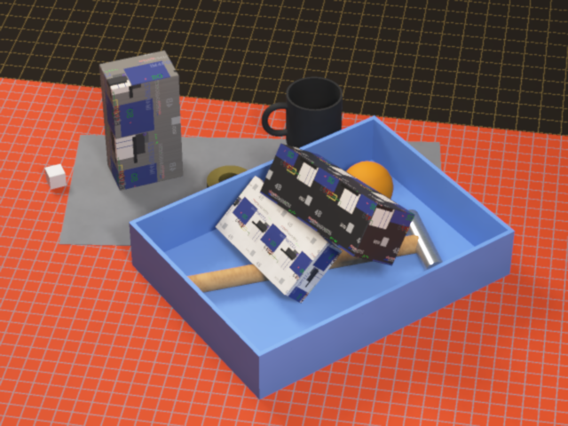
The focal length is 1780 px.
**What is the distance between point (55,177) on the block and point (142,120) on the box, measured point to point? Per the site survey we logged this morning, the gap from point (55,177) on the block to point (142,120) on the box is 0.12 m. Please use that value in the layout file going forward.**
0.12 m

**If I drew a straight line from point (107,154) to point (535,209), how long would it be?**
about 0.46 m

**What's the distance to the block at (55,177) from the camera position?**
about 1.89 m

